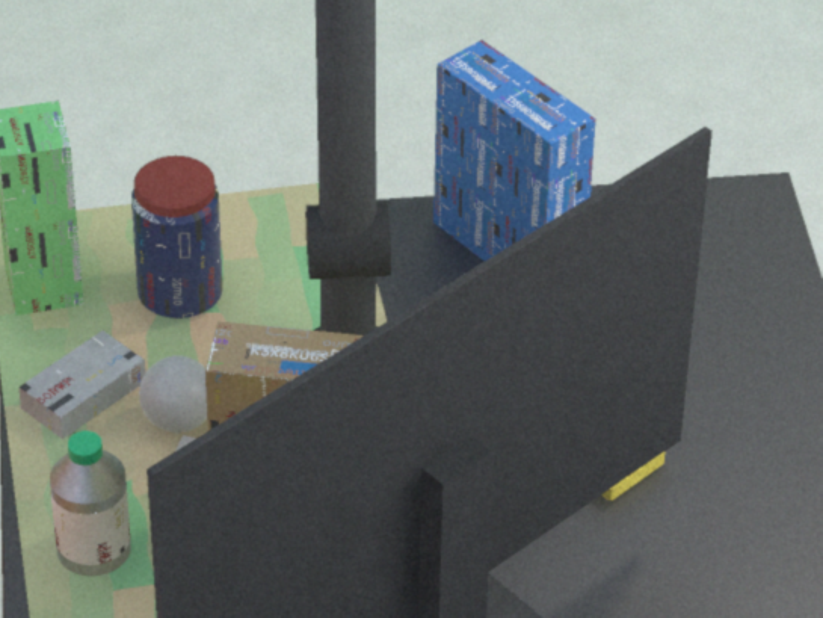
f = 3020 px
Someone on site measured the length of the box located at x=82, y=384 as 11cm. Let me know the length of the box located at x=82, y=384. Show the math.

Physical span ~ 11.0 cm (given)
Answer: 11.0 cm
